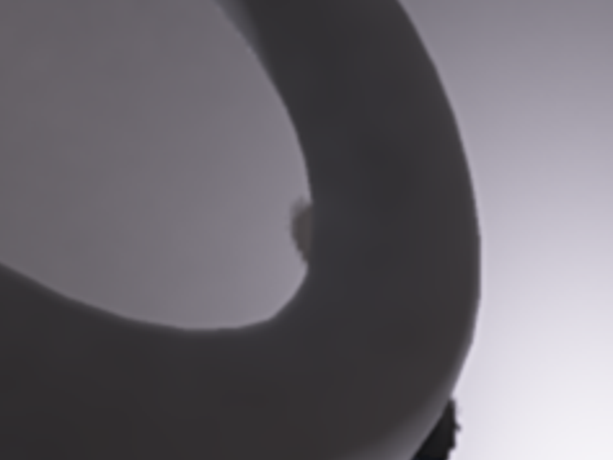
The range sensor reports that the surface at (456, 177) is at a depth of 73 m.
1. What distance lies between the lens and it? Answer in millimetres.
Roughly 73 mm. The 73 m figure must have the wrong number or unit.
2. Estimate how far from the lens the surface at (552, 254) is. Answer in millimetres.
130 mm
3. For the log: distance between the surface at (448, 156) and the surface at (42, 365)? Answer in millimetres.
33 mm
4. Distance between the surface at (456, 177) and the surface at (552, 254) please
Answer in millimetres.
59 mm
